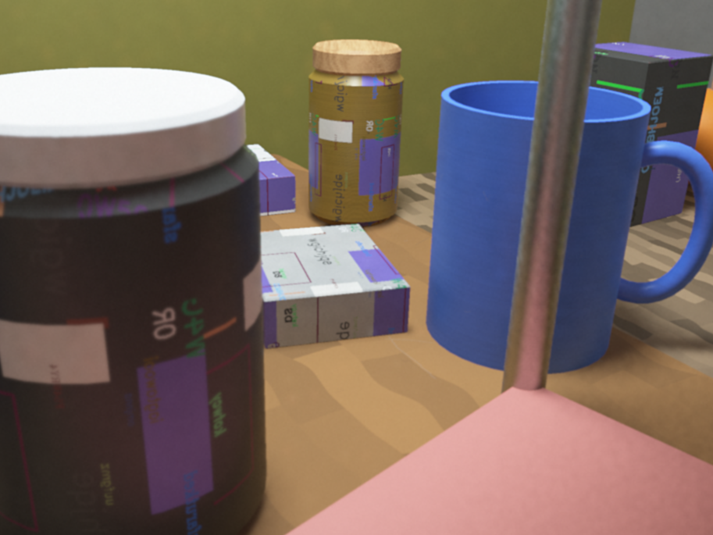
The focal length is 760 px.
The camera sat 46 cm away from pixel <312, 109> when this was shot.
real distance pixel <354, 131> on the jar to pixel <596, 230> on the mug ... 19 cm
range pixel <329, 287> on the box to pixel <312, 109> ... 16 cm
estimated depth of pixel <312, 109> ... 46 cm
